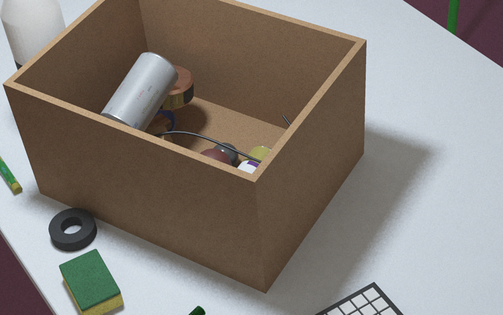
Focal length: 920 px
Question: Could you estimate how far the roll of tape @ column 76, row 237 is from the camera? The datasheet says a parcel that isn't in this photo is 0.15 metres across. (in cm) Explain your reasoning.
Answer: True span ≈ 6.6 cm
Edges: (50, 237), (95, 222)
Span in pixels = sqrt((95 - 50)^2 + (237 - 222)^2) = 47 px
Depth = focal length * true span / span in pixels = 920 * 6.6 / 47 = 129.2 cm
